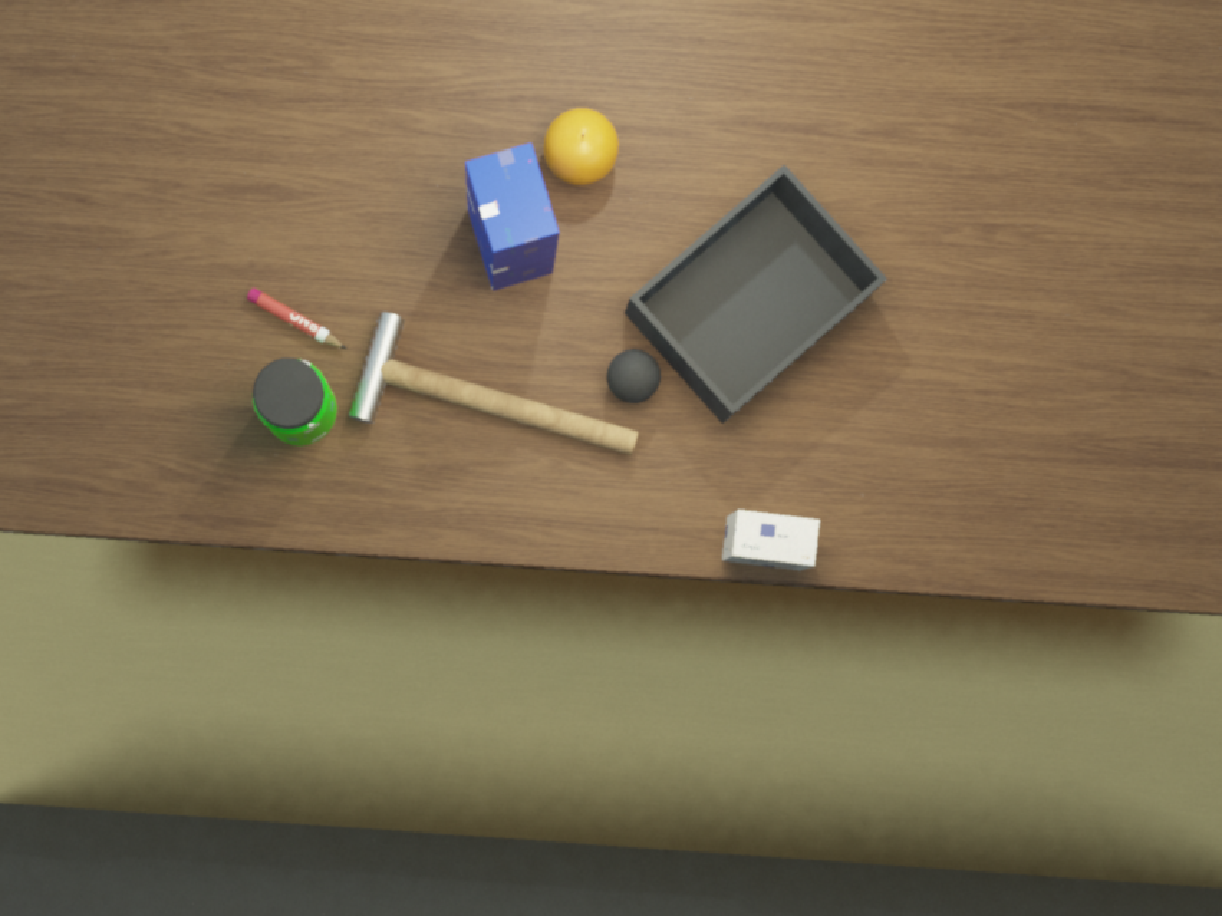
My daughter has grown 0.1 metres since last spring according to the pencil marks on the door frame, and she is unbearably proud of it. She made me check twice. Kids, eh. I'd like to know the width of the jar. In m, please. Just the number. 0.07
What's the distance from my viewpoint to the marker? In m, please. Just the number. 1.73
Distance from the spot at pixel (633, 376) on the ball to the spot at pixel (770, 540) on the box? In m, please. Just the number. 0.21
